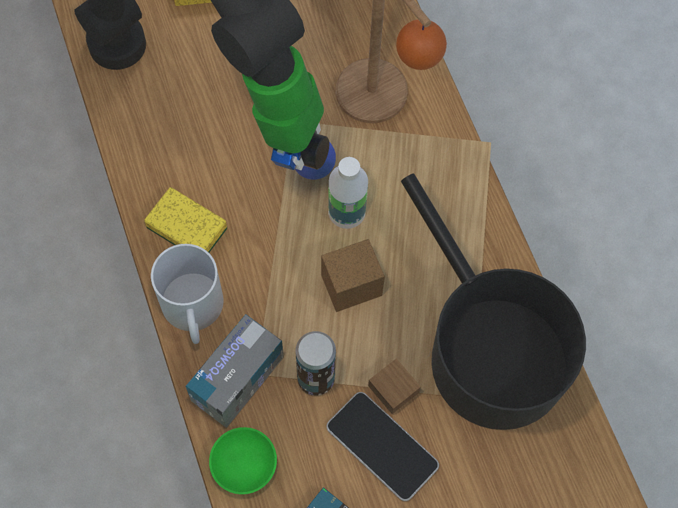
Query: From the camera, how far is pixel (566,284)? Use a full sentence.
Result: The camera is separated from pixel (566,284) by 8.1 feet.
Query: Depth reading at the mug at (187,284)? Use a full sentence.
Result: The distance from the camera to the mug at (187,284) is 5.6 feet.
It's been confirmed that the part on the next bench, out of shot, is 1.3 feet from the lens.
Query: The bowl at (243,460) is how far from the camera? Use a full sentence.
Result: The z-distance from the camera to the bowl at (243,460) is 5.3 feet.
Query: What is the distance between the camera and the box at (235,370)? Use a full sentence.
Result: In camera coordinates, the box at (235,370) has a depth of 5.2 feet.
